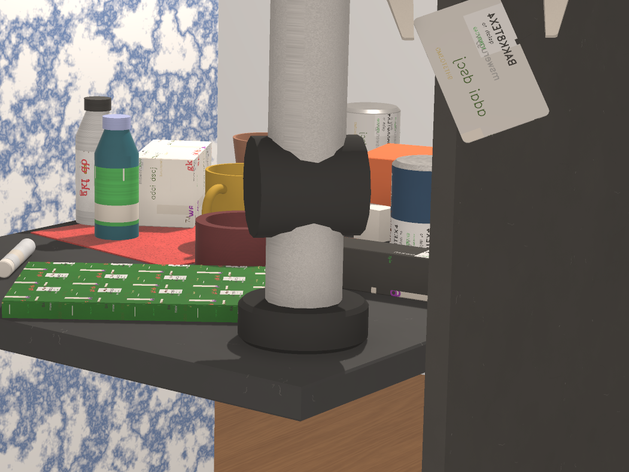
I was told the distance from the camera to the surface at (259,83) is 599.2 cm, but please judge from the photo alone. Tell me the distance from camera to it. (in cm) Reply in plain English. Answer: That's 483.8 cm.
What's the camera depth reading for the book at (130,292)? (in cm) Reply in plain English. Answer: Around 173.5 cm.
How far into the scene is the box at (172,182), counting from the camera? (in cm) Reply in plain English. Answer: Roughly 208.3 cm.
